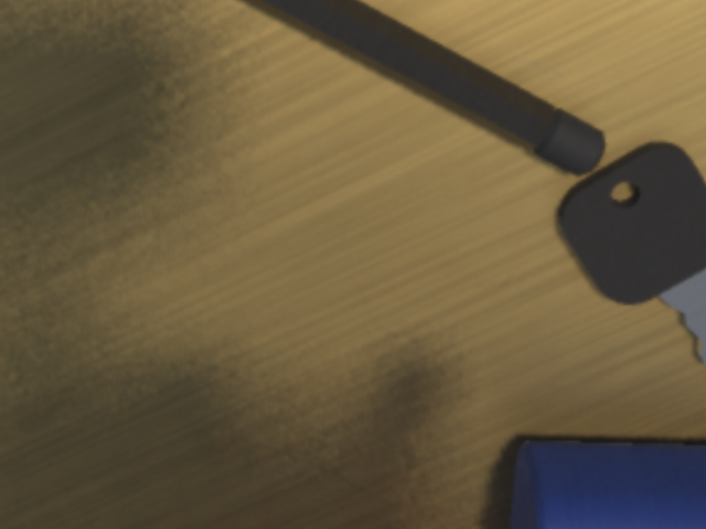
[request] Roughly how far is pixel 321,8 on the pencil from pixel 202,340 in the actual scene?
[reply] 5.5 cm
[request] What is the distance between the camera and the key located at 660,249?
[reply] 18 cm
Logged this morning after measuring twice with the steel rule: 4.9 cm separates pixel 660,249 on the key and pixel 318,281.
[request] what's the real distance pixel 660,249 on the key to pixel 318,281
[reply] 4.9 cm
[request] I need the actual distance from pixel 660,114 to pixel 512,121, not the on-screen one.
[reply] 2.2 cm
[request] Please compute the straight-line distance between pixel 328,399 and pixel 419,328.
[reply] 1.8 cm
